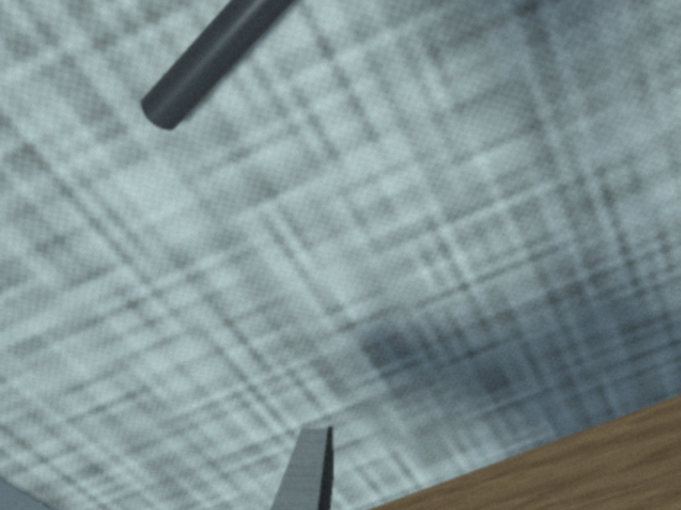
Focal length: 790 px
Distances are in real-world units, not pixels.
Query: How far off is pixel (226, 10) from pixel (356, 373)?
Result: 91 mm.
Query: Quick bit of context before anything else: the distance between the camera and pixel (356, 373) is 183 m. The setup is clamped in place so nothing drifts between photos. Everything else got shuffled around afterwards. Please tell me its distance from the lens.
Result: I think there's been a mix-up: it looks like 183 mm, not 183 m.
